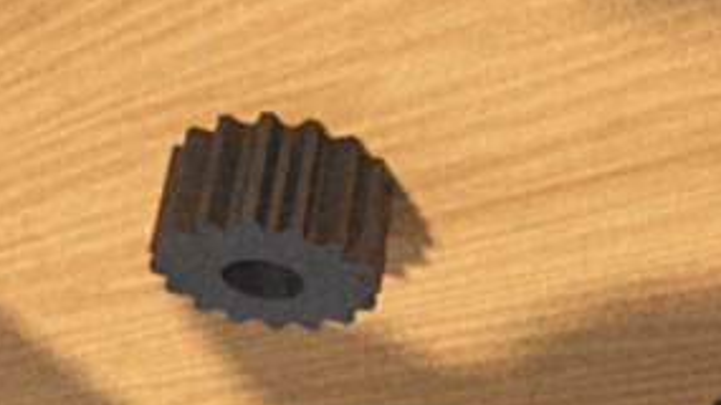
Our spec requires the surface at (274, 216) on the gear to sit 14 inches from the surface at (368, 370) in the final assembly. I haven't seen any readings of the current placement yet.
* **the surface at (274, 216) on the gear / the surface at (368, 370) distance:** 2.7 inches
